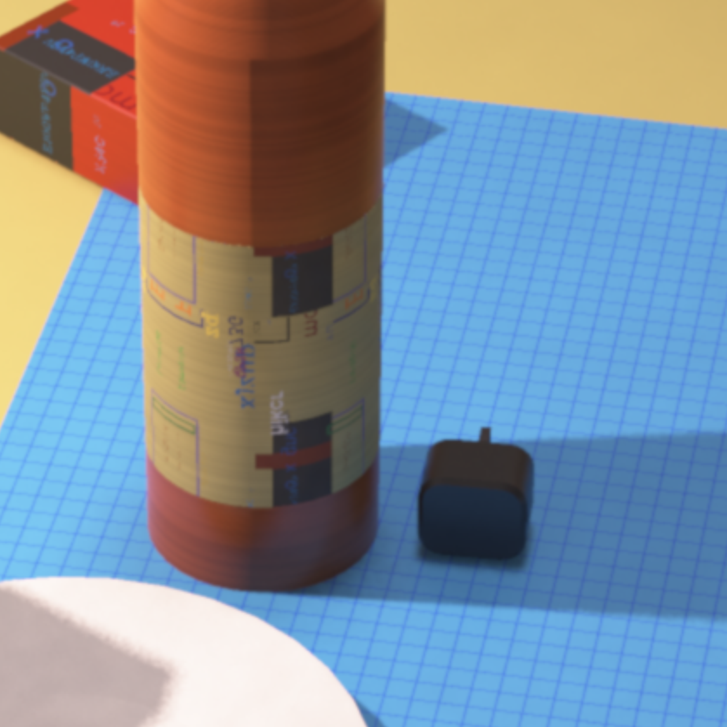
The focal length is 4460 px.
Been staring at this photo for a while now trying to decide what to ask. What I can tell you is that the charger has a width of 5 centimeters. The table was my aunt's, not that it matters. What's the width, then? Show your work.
Actual size ≈ 5.0 cm (your figure)
Answer: 5.0 cm
